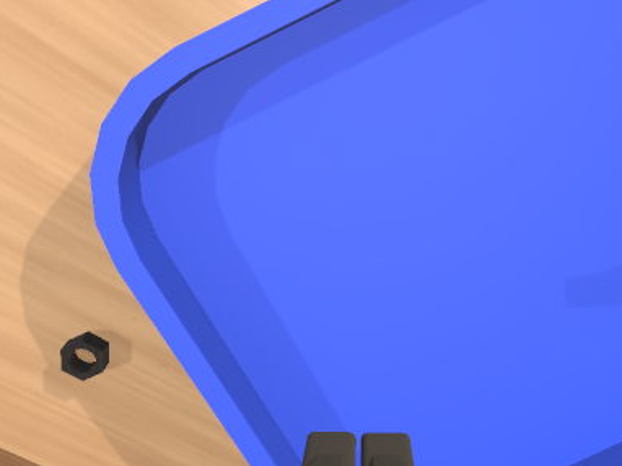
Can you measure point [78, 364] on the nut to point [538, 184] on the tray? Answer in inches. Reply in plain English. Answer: The straight-line distance between point [78, 364] on the nut and point [538, 184] on the tray is 6.4 inches.
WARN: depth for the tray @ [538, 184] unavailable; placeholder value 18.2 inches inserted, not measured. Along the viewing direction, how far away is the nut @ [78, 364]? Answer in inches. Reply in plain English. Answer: Along the camera's viewing axis, the nut @ [78, 364] is 7.9 inches out.
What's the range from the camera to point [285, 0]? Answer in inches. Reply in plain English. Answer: The range from the camera to point [285, 0] is 5.8 inches.
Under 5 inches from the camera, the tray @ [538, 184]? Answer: no
